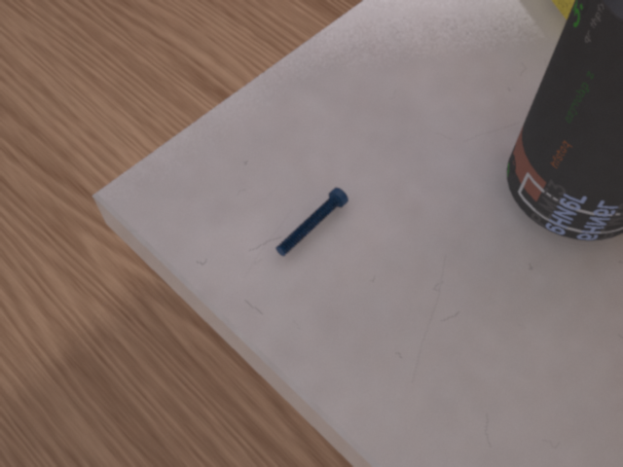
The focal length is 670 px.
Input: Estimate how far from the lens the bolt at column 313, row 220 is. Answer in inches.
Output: 12
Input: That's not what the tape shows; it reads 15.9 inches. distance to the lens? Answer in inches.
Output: 15.9
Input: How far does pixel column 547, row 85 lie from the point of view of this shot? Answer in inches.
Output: 13.8
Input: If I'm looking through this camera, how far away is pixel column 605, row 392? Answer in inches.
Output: 14.1
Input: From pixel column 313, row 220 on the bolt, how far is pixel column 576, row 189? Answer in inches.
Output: 5.9
